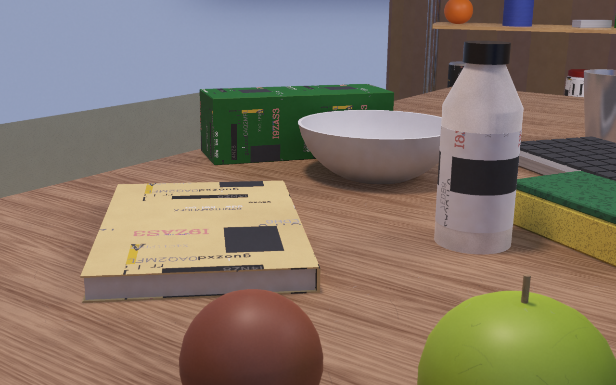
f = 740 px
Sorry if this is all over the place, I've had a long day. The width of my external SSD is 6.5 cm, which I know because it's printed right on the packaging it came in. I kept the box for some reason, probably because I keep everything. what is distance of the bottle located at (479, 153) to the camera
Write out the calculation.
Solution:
Real size ≈ 5.1 cm
Endpoints: (440, 144), (519, 150)
Size in pixels = √((519 - 440)² + (150 - 144)²) = 79 px
Depth = focal length × real size / size in pixels = 740 × 5.1 / 79 = 47.8 cm
